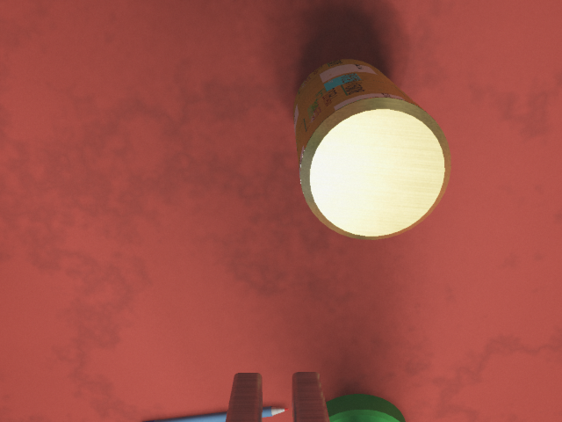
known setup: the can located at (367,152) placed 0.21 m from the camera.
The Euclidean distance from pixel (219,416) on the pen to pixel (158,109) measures 0.25 m.
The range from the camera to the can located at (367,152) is 0.21 m.
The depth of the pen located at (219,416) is 0.42 m.
